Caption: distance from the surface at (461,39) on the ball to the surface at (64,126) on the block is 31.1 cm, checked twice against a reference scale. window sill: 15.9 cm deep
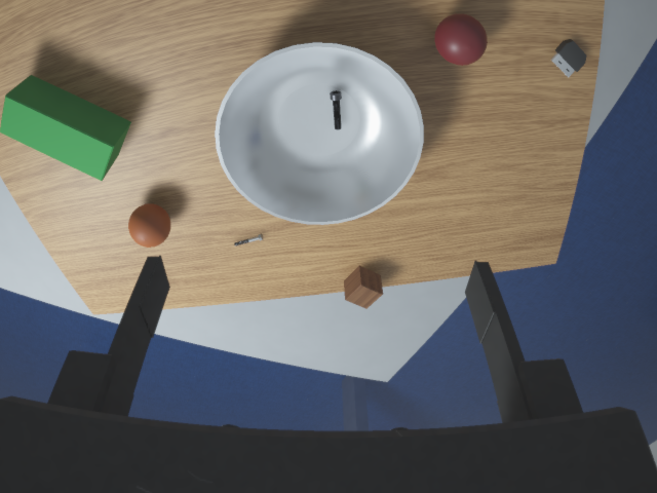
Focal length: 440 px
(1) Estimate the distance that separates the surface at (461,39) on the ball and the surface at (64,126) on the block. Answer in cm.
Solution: 31.1 cm
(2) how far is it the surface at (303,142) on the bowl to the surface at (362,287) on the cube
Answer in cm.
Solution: 16.9 cm
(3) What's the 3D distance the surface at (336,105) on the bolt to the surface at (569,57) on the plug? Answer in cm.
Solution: It comes to 20.4 cm.
